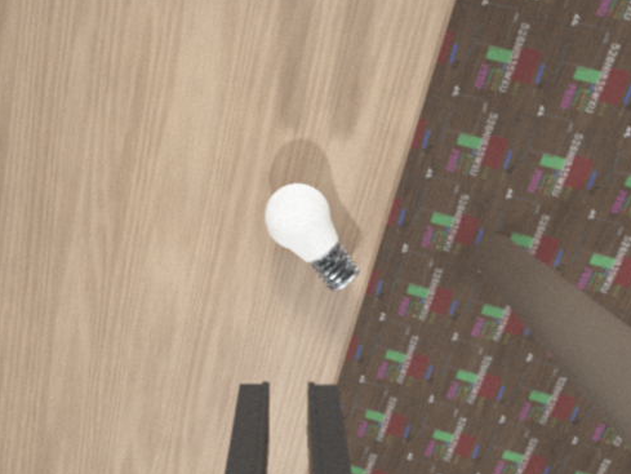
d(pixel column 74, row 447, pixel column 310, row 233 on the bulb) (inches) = 6.3
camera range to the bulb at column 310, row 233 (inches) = 6.1
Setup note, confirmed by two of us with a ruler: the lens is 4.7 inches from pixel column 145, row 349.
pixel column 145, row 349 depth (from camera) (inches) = 4.7
